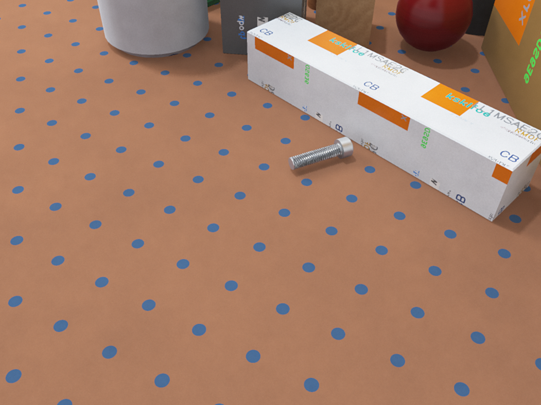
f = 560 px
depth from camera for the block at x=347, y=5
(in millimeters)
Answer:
421 mm
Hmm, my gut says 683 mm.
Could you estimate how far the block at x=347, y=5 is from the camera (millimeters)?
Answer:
421 mm
